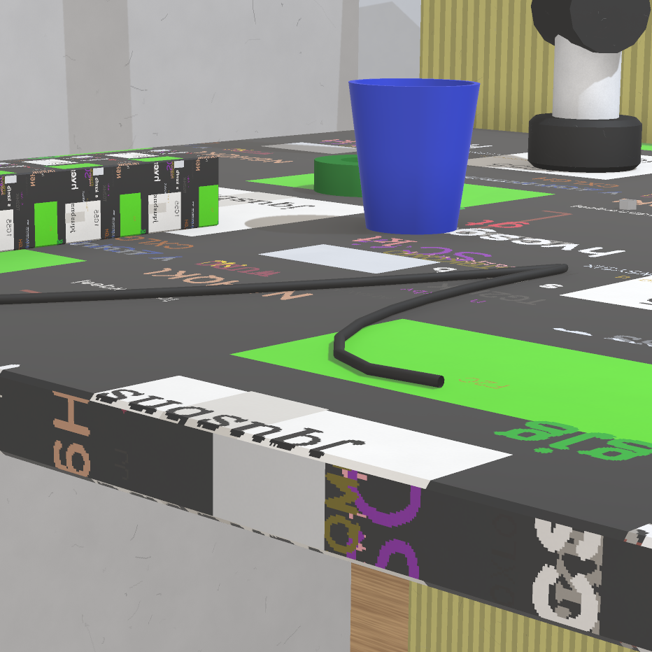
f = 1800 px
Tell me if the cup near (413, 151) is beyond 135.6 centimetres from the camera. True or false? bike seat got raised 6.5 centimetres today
false
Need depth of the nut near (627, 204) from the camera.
102.9 centimetres
